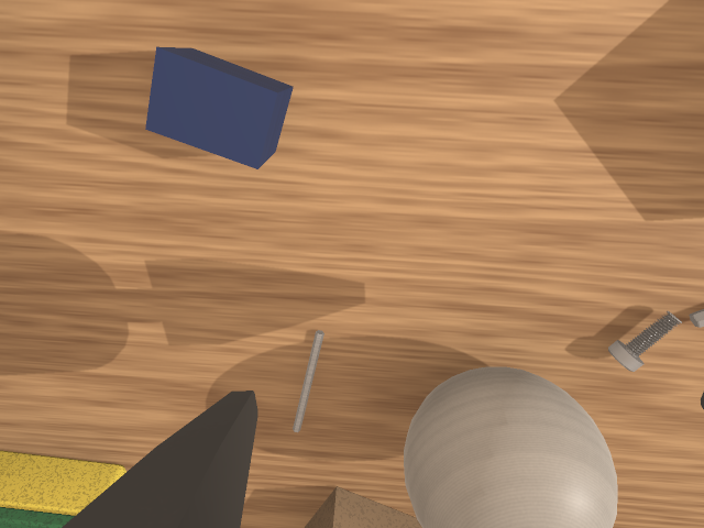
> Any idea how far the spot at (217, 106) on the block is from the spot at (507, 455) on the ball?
0.122 m
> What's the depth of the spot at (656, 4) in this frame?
0.116 m
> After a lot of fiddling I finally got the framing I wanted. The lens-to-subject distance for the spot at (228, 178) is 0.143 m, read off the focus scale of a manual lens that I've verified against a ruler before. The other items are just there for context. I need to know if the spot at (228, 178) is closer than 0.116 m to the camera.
no
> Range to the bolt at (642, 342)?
0.154 m
